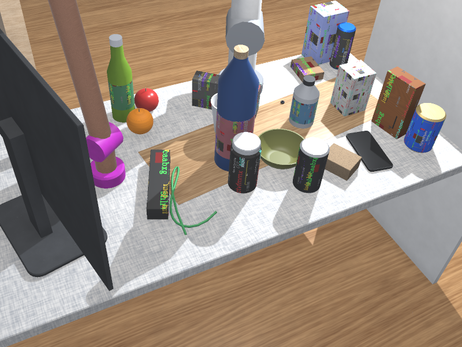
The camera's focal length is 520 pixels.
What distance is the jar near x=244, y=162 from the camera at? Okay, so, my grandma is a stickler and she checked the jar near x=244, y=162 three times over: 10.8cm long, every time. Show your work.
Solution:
True size = 10.8 cm (from the question)
Edges: (242, 192), (247, 132)
Size in pixels = sqrt((247 - 242)^2 + (192 - 132)^2) = 60 px
Distance = focal length * true size / size in pixels = 520 * 10.8 / 60 = 93.6 cm
